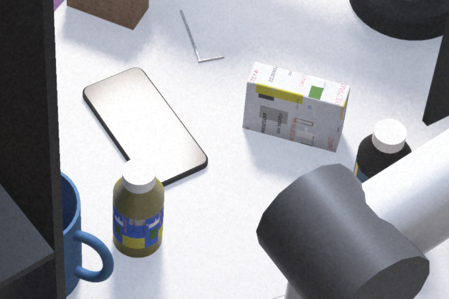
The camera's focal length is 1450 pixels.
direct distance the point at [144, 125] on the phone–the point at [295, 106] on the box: 0.15 m
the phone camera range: 1.44 m
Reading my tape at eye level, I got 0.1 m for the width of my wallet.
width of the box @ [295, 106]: 0.1 m
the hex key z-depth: 1.53 m
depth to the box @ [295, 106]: 1.41 m
